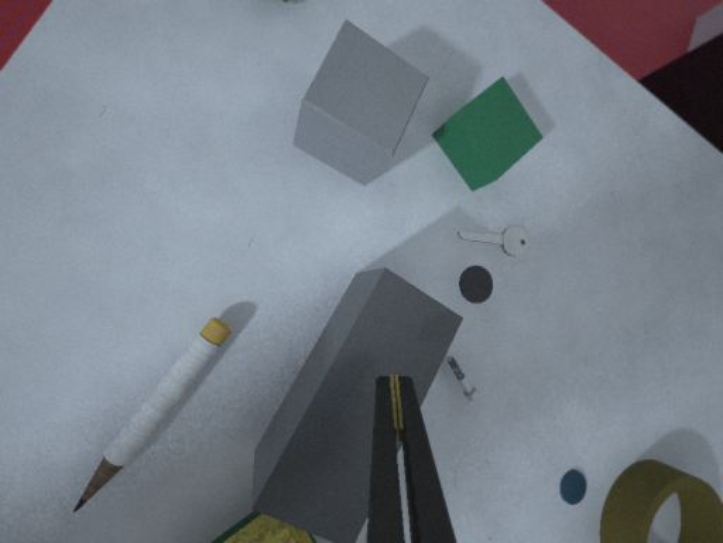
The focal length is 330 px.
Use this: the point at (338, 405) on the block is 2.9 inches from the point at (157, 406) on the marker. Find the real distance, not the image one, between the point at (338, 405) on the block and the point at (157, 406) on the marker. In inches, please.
2.9 inches
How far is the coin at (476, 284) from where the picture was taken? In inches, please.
7.3 inches
